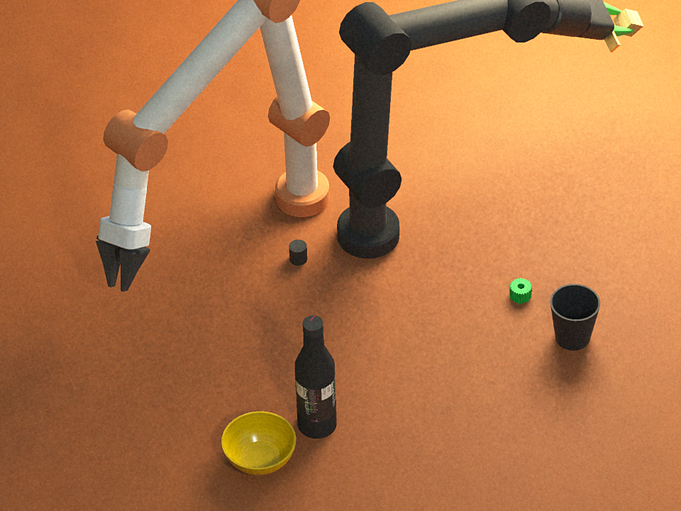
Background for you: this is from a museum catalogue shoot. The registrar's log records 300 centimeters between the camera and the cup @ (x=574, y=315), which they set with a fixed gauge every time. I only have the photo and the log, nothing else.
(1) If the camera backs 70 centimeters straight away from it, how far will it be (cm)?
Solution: 370 centimeters
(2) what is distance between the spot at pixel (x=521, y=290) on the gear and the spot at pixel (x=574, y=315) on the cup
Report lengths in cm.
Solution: 7 centimeters
